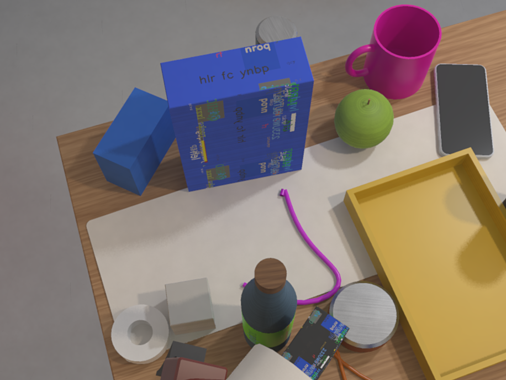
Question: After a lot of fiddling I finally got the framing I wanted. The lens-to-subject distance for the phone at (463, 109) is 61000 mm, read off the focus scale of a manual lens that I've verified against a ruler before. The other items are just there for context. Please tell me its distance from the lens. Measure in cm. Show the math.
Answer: 61000 mm can't be right, so I'll go by the picture.
Physical span ~ 7.6 cm
Endpoints: (436, 113), (489, 109)
Span in the image = sqrt((489 - 436)**2 + (113 - 109)**2) = 53 px
Focal length ~ 620 px
Depth = focal length * physical span / span in the image = 620 * 7.6 / 53 = 88.9 cm
